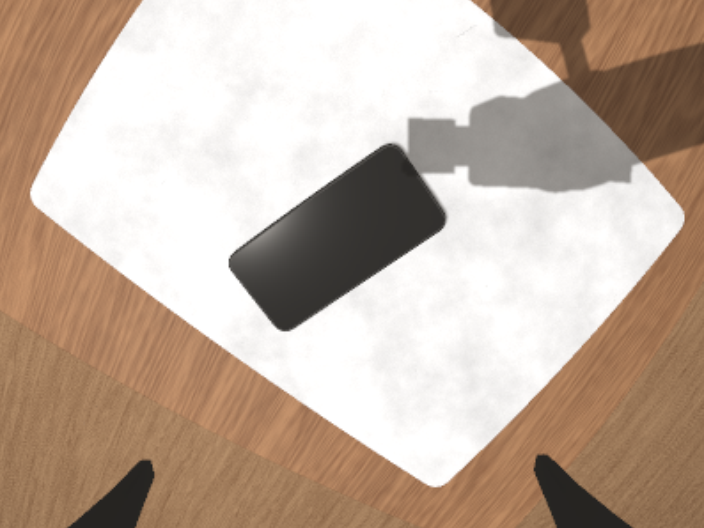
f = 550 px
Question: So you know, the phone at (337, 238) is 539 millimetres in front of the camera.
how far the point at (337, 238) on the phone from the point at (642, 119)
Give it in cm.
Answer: 34.9

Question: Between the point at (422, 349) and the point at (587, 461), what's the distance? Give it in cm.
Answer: 183.5

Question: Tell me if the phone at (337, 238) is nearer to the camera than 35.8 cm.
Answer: No.

